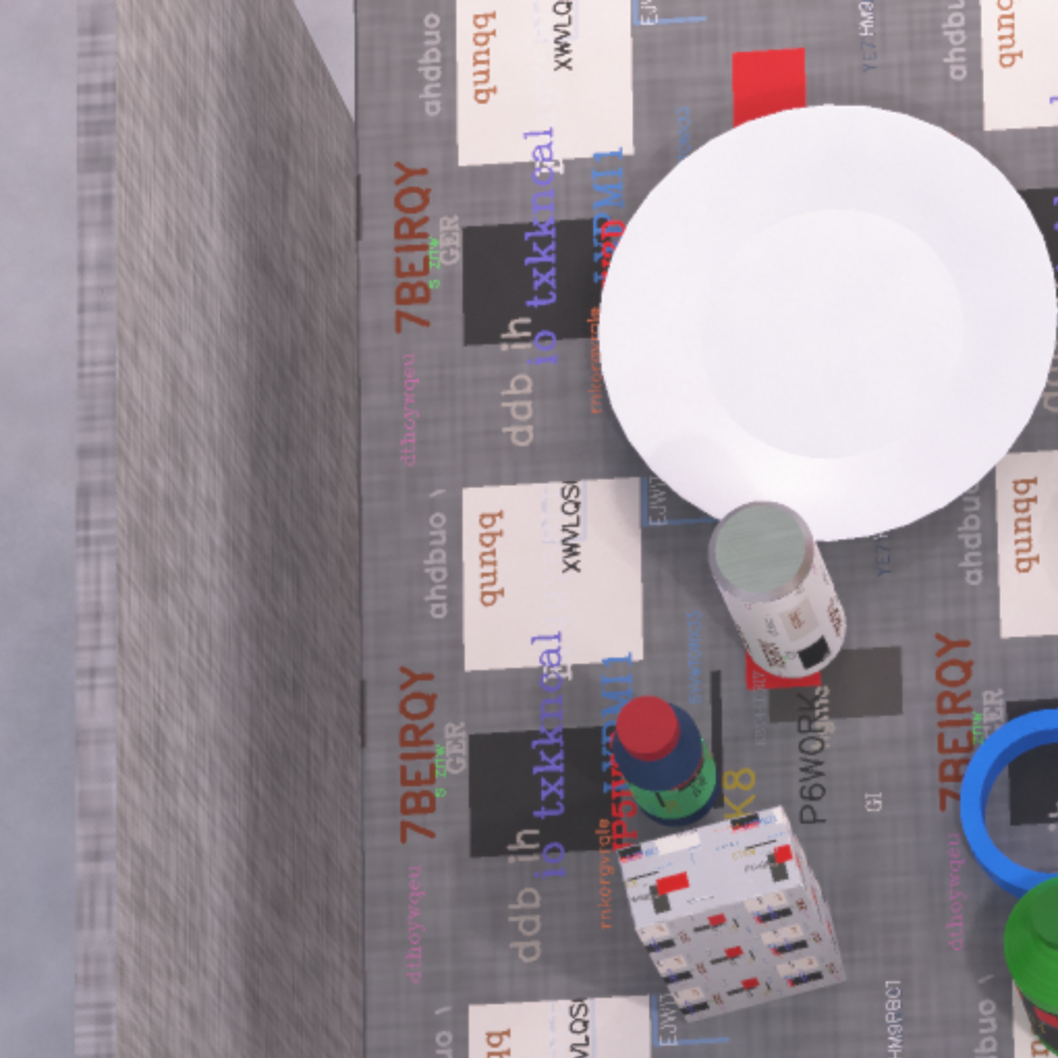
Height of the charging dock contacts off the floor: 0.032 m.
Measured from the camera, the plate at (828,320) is 4.19 m away.
